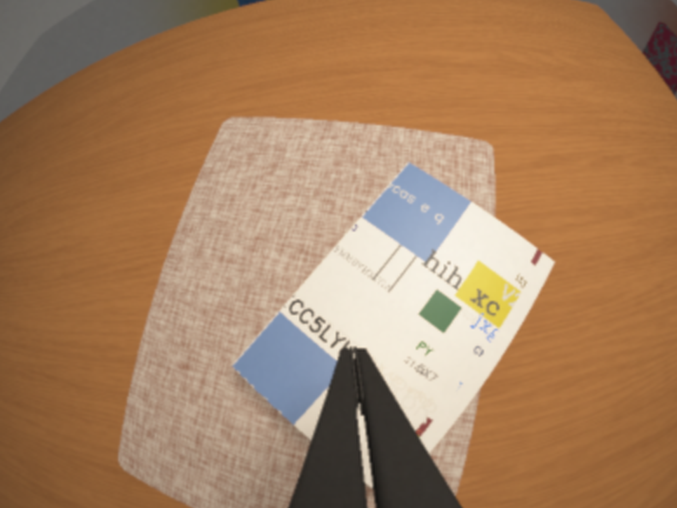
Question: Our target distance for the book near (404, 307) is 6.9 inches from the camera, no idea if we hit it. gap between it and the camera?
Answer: About 8.7 inches

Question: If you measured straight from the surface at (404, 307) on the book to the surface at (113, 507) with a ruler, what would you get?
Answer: About 12.8 inches

